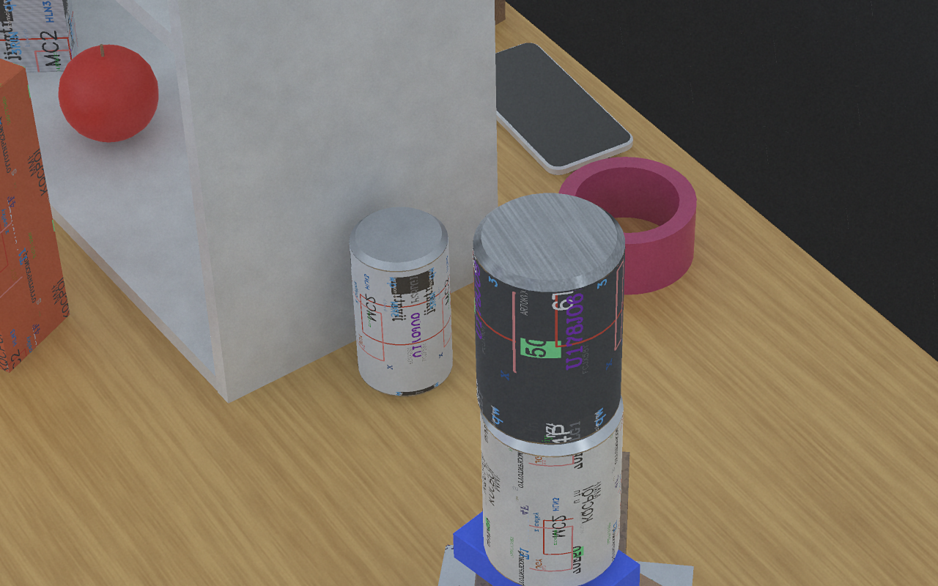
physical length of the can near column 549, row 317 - 5 inches
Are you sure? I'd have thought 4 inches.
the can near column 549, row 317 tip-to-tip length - 5 inches
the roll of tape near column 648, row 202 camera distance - 67.9 inches
